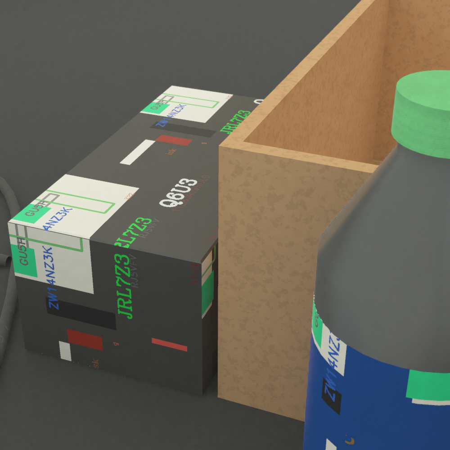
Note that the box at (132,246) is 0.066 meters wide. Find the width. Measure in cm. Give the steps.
Physical size = 6.6 cm (as stated)
Answer: 6.6 cm
